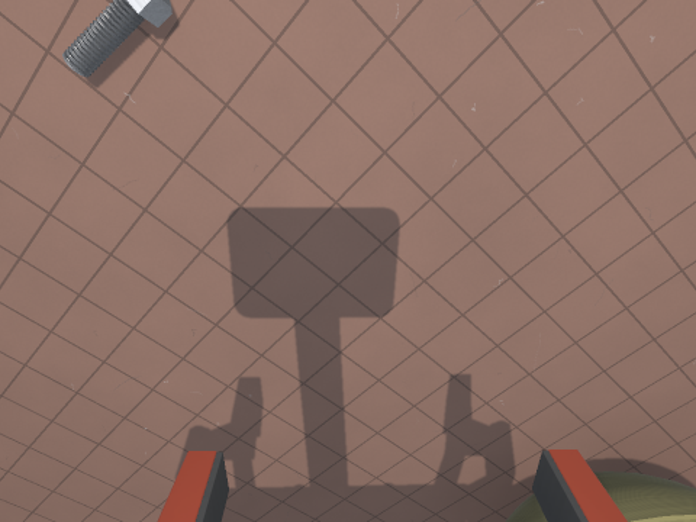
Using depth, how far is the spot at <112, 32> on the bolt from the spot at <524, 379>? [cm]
19.2 centimeters
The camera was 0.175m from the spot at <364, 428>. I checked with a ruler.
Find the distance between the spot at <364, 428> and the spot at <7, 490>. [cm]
16.4 centimeters
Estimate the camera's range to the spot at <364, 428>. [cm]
17.5 centimeters
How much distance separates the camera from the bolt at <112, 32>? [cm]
9.7 centimeters
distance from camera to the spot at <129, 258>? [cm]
13.3 centimeters
